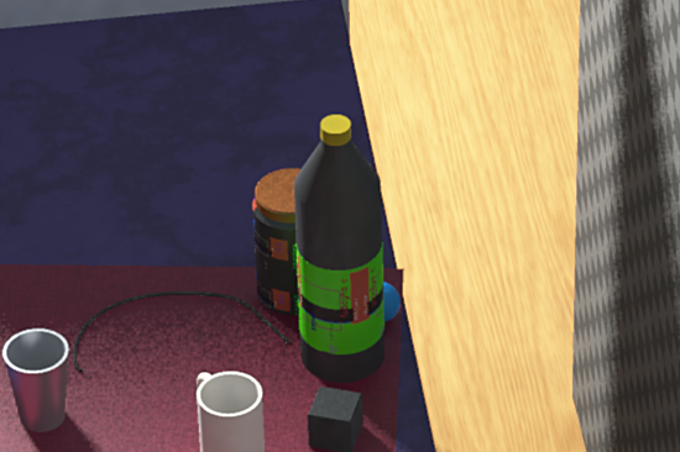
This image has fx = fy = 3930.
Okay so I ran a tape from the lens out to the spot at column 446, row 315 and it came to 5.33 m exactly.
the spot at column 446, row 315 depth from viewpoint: 5.33 m
